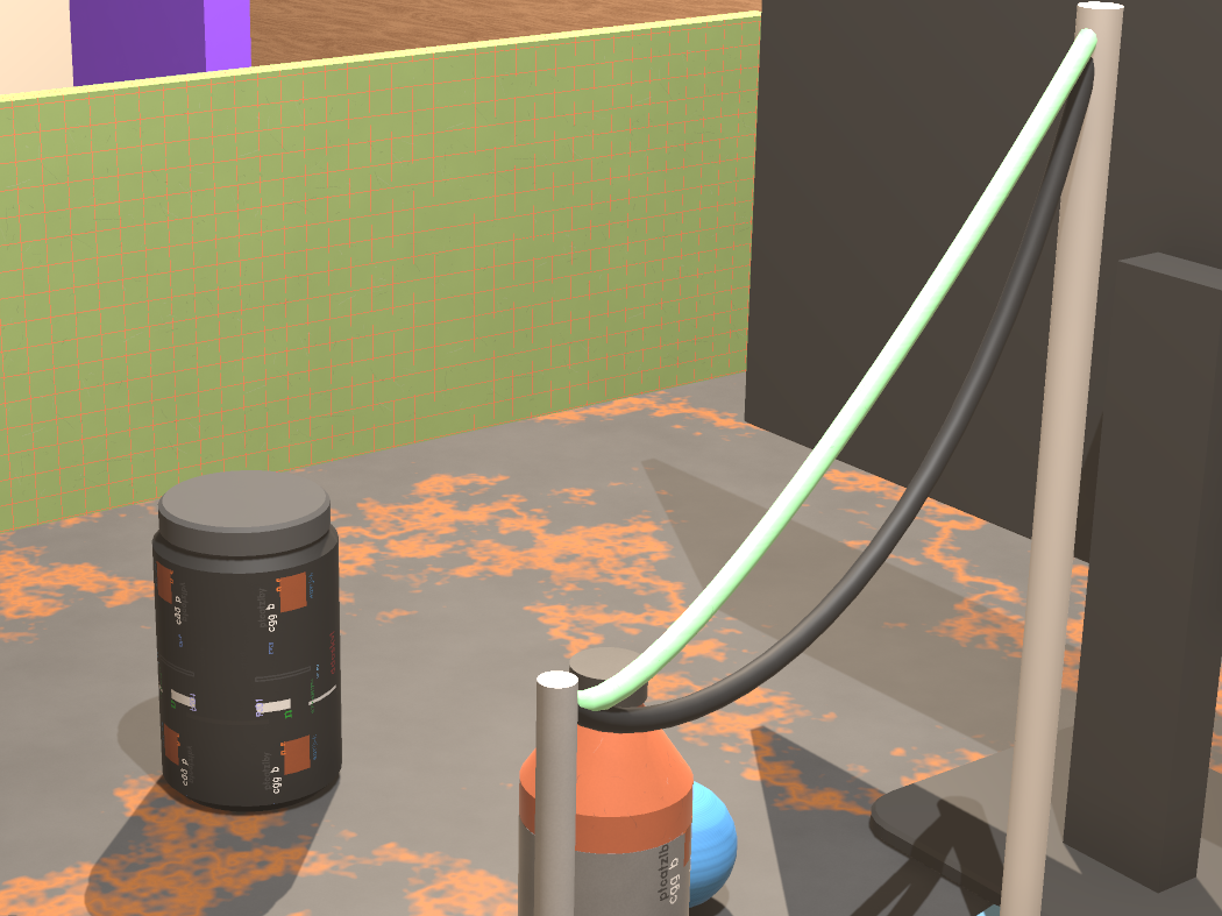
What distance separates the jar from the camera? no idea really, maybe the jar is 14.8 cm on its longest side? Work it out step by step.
True span ≈ 15.8 cm
Edge pixels: (243, 470), (251, 810)
Apparent span = √((251 - 243)² + (810 - 470)²) = 340 px
Focal length ≈ 2450 px
Depth = focal length × true span / apparent span = 2450 × 15.8 / 340 = 113.9 cm
